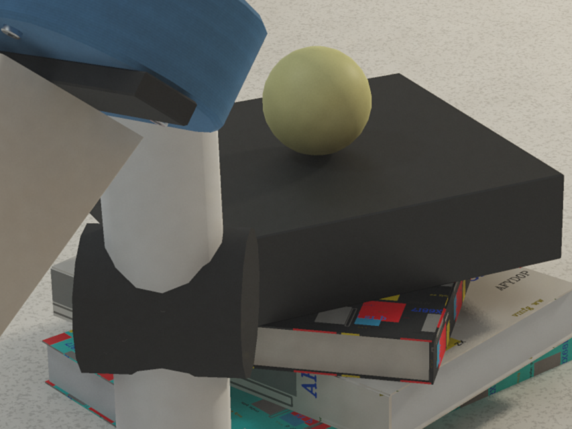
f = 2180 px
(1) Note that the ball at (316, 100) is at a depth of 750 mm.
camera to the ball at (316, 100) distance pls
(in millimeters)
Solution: 750 mm.
